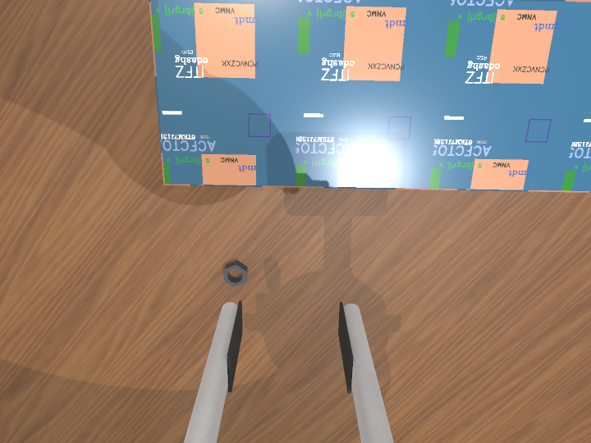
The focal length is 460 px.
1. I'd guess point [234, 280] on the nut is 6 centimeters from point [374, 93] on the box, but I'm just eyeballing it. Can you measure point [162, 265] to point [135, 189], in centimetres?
5 centimeters
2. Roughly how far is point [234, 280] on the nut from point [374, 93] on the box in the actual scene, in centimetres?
15 centimeters
